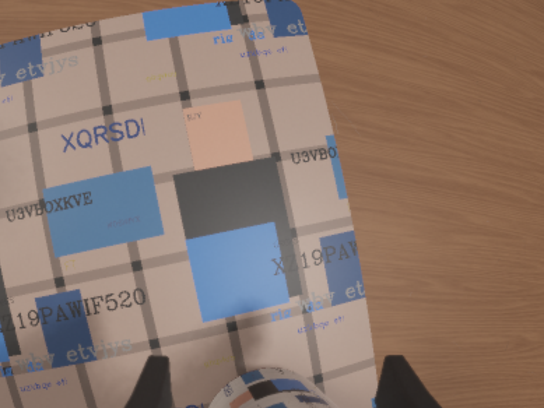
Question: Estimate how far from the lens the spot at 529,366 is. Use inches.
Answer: 11.4 inches

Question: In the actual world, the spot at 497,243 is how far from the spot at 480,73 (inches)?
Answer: 4.8 inches

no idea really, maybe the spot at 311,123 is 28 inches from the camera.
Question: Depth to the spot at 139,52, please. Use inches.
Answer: 9.3 inches

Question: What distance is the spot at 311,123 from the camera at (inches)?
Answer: 10.1 inches

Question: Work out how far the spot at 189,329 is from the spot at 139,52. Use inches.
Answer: 6.2 inches

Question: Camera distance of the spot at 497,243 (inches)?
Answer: 11.3 inches

